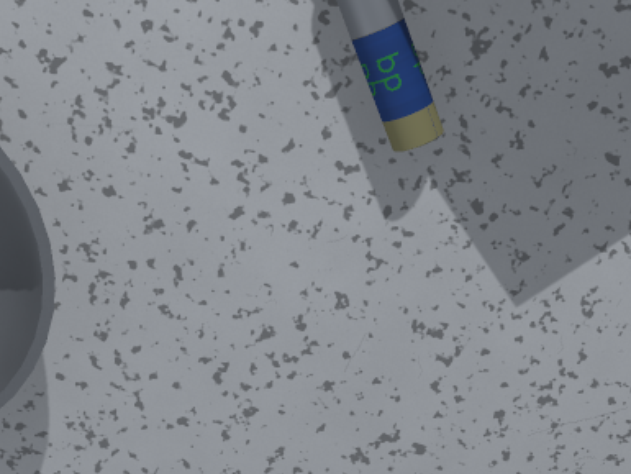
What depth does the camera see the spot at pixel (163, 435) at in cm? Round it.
~25 cm
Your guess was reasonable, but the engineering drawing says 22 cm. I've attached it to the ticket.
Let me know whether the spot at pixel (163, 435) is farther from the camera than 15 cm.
yes
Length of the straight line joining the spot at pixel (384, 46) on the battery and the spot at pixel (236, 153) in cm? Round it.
~4 cm
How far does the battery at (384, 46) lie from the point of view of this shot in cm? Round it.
~18 cm
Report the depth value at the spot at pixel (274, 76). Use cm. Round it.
~20 cm
